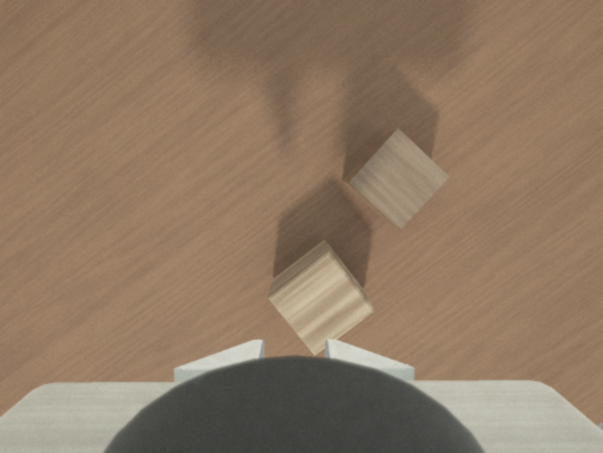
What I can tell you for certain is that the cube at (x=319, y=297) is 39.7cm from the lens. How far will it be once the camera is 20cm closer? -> Going by the figure you gave, it's 19.7cm.
